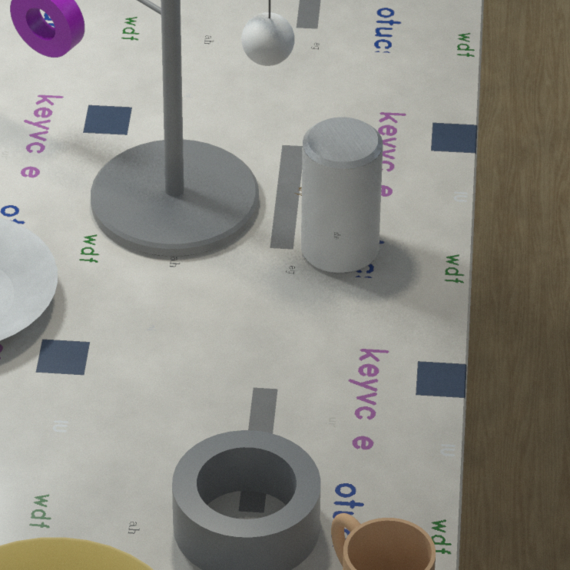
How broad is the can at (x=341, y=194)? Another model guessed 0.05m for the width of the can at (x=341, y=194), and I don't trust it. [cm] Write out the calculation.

Distance from the camera: about 249.9 cm
Edges: (302, 193), (380, 196)
Size in the image = sqrt((380 - 302)^2 + (196 - 193)^2) = 78 px
Focal length: about 3030 px
Physical size = distance from the camera * size in the image / focal length = 249.9 * 78 / 3030 = 6.4 cm
